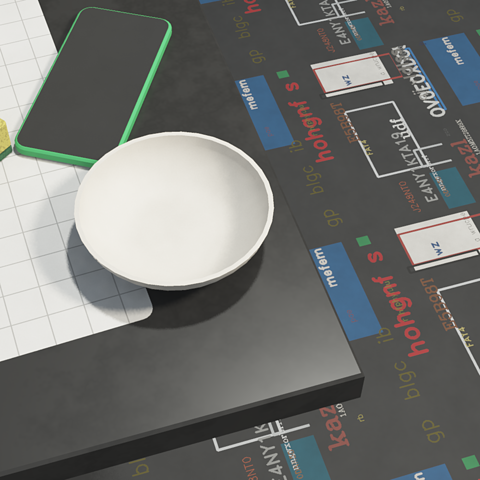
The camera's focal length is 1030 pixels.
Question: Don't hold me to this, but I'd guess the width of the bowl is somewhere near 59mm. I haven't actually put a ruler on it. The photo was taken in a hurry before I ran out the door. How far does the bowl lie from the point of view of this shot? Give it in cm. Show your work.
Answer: Actual span ≈ 12.6 cm
Edges: (74, 211), (272, 211)
Apparent span = 272 - 74 = 198 px
Depth = focal length × actual span / apparent span = 1030 × 12.6 / 198 = 65.5 cm
